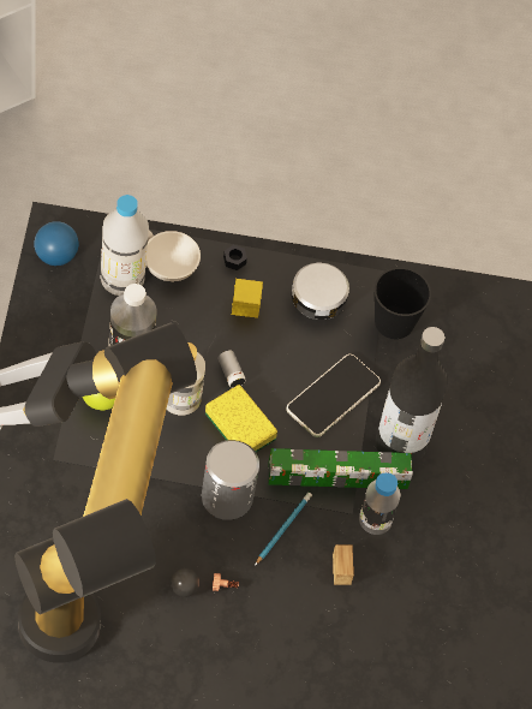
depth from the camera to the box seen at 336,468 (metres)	3.1
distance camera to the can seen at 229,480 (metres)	3
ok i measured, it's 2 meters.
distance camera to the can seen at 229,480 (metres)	2
